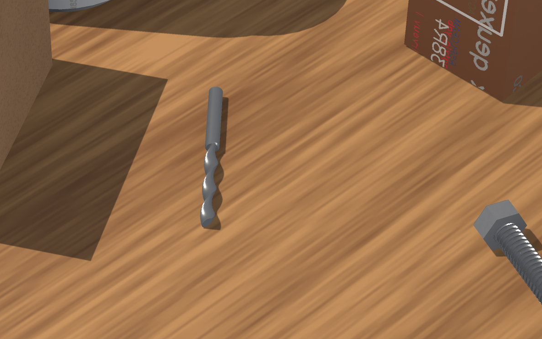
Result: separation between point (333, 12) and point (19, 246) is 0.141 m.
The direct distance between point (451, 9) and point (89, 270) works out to 0.14 m.
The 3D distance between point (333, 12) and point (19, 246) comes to 0.141 m.
